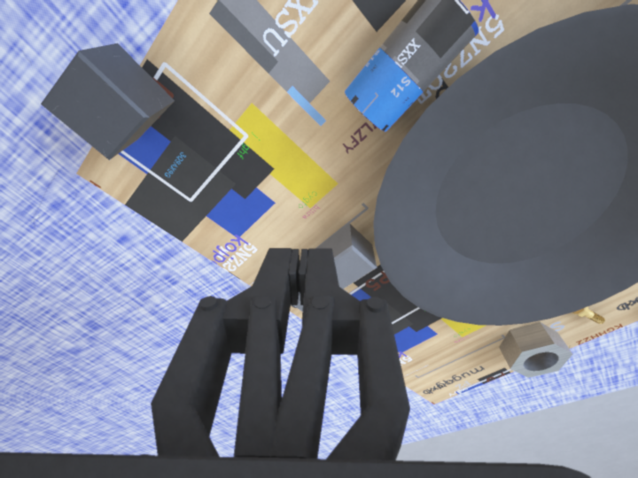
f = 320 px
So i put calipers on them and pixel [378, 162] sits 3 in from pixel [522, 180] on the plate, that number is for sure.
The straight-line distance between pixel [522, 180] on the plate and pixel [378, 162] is 3 in.
